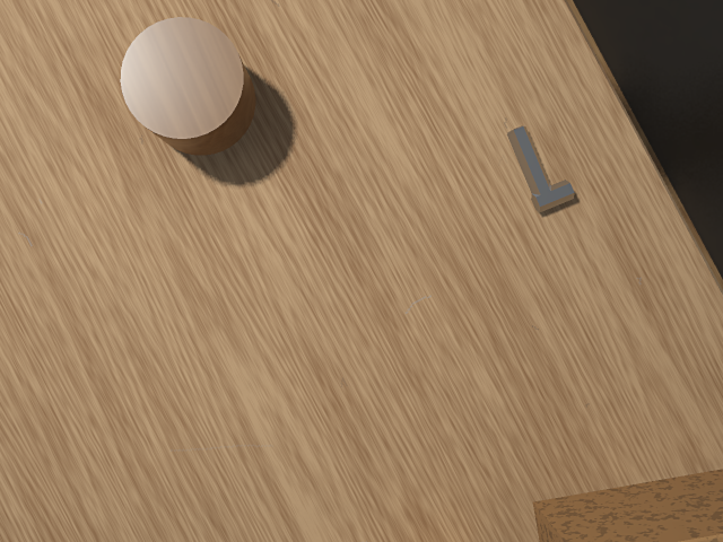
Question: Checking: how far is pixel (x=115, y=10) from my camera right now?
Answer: about 0.3 m

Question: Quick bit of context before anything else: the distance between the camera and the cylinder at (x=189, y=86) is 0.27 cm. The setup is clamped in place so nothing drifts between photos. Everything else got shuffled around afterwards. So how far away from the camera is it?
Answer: I think there's been a mix-up: it looks like 0.27 m, not 0.27 cm.

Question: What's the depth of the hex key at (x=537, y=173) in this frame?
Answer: about 0.3 m

